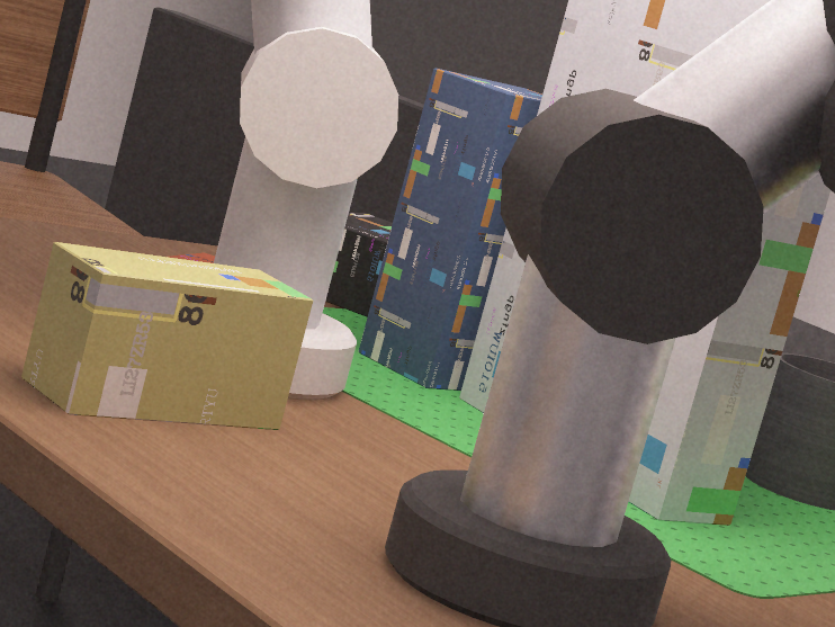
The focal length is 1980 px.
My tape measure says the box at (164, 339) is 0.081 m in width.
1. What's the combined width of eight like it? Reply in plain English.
Going by the figure you gave, it's 0.648 m.
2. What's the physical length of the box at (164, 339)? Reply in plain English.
The longest visible dimension of the box at (164, 339) is 0.128 m.
